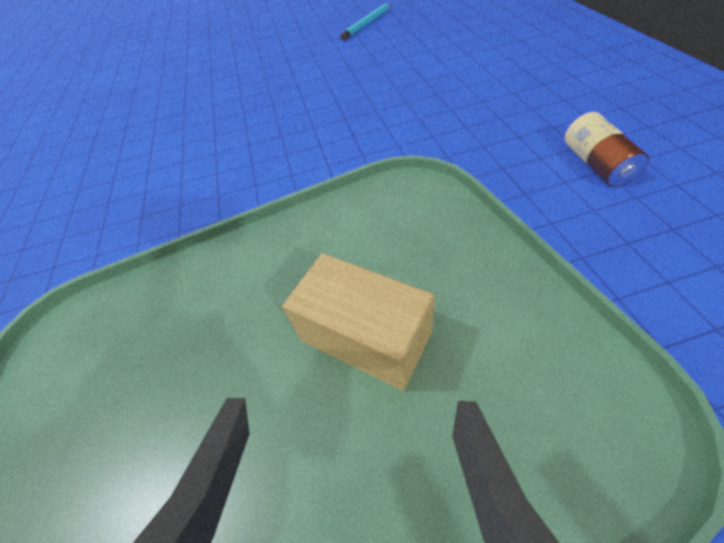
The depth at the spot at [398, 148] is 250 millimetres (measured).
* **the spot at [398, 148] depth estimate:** 250 millimetres
